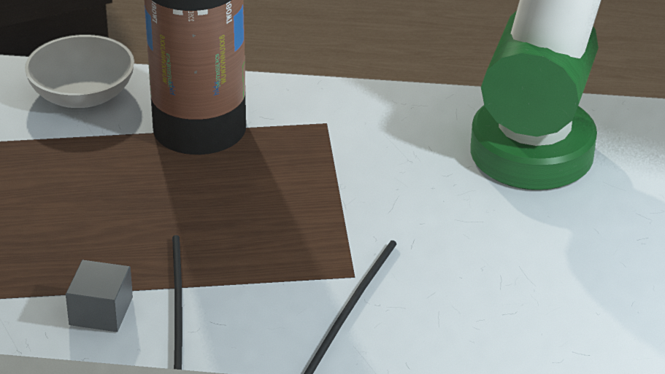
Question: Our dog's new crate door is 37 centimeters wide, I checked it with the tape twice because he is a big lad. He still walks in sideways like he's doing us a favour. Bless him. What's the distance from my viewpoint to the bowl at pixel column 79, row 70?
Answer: 168 centimeters

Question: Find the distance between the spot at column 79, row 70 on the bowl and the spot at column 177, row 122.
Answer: 17 centimeters

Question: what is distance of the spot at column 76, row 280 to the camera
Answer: 139 centimeters

